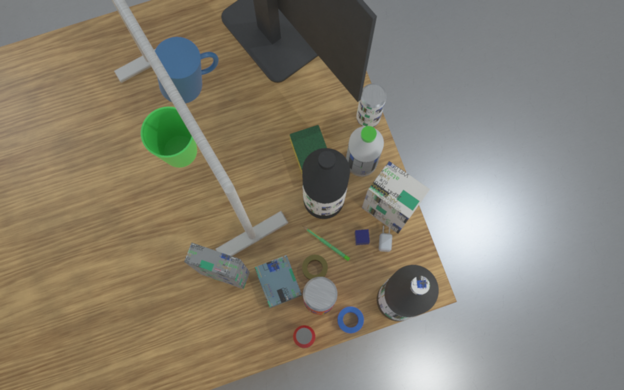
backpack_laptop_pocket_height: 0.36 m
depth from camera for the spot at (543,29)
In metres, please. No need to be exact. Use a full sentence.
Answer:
The distance from the camera to the spot at (543,29) is 2.4 m.
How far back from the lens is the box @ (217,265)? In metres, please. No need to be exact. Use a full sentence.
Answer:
The box @ (217,265) sits 1.3 m from the camera.
